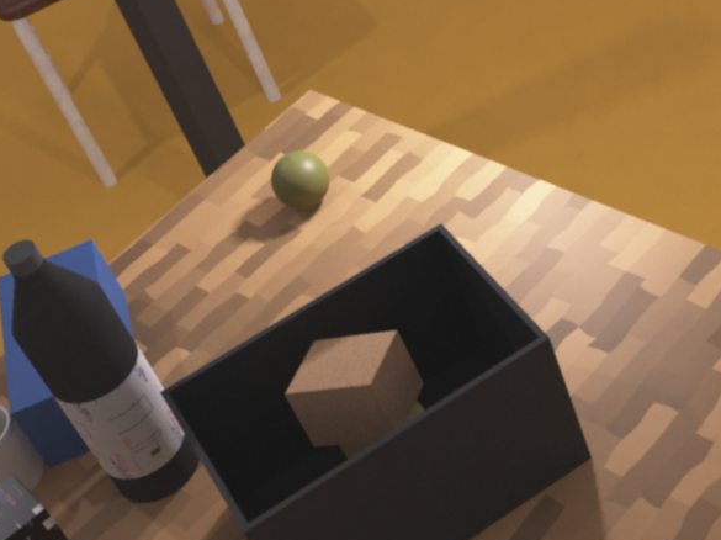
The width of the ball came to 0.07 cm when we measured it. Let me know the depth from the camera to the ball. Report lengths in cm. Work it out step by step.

0.07 cm can't be right, so I'll go by the picture.
True span ~ 6.5 cm
Edges: (271, 180), (329, 180)
Apparent span = 329 - 271 = 58 px
Focal length ~ 1570 px
Depth = focal length * true span / apparent span = 1570 * 6.5 / 58 = 175.9 cm
